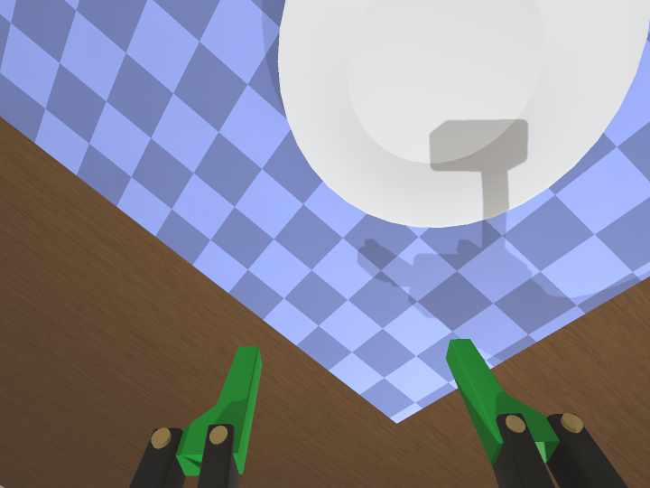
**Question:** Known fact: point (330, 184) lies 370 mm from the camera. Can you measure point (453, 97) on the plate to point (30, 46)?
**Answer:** 500 mm

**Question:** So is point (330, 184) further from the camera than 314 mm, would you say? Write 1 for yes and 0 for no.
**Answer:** 1

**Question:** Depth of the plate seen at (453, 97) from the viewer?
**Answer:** 331 mm

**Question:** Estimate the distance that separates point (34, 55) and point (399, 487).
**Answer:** 3215 mm

